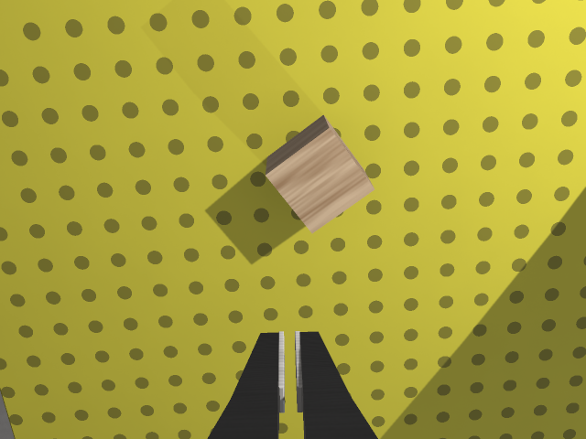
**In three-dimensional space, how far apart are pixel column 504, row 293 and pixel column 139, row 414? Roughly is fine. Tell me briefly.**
Straight line: 27 cm.

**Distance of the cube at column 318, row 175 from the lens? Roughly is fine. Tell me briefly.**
Approximately 30 cm.

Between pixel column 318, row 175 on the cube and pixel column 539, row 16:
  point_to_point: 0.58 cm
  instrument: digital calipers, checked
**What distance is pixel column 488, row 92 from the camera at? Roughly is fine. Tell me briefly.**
Maybe 33 cm.

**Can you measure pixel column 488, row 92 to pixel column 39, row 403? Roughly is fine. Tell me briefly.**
Around 37 cm.

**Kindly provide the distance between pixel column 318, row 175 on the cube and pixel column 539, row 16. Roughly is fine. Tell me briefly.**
About 16 cm, going by the photo. Is 0.58 cm a typo?

